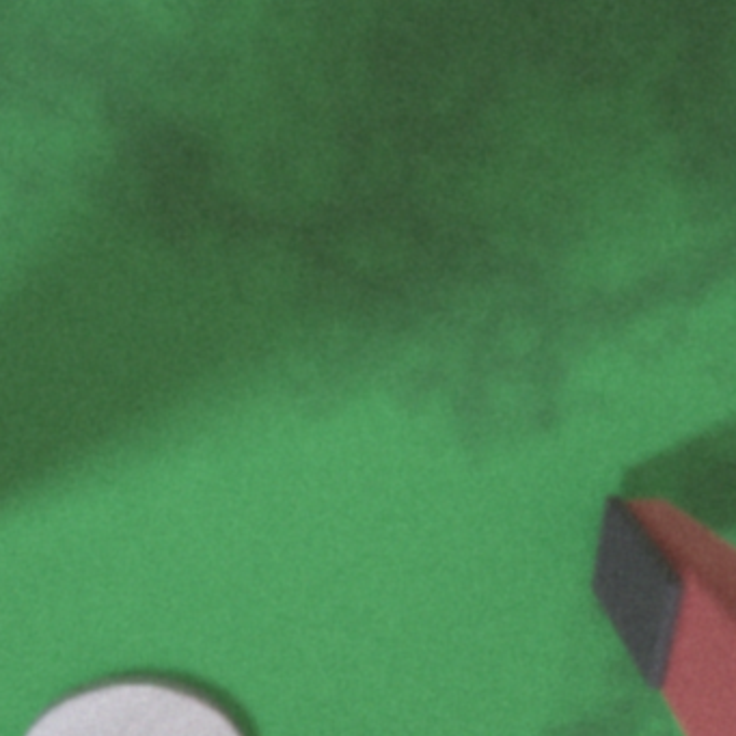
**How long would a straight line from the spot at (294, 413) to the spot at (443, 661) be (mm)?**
36 mm

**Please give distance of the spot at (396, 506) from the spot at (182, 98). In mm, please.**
44 mm

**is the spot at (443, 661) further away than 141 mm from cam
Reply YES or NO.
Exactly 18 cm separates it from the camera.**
YES

